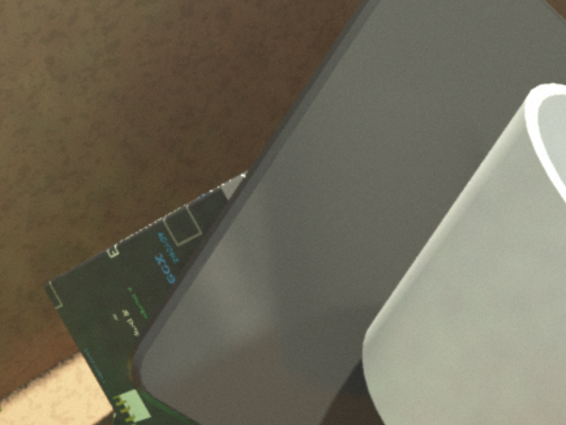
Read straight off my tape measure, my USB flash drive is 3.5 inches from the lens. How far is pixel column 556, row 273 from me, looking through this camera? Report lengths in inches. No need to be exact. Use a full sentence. The range from the camera to pixel column 556, row 273 is 7 inches.
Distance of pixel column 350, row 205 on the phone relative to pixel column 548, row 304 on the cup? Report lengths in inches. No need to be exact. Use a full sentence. Pixel column 548, row 304 on the cup and pixel column 350, row 205 on the phone are 3 inches apart.
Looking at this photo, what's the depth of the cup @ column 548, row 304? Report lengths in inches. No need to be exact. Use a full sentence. The depth of the cup @ column 548, row 304 is 7 inches.
